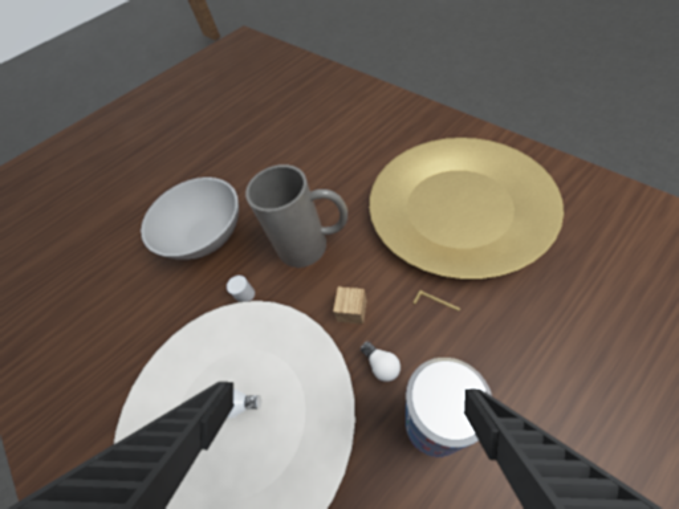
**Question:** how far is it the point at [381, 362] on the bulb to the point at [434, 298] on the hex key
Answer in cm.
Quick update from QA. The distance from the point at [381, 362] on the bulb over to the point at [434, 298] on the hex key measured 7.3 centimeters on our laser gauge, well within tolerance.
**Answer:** 7.3 centimeters

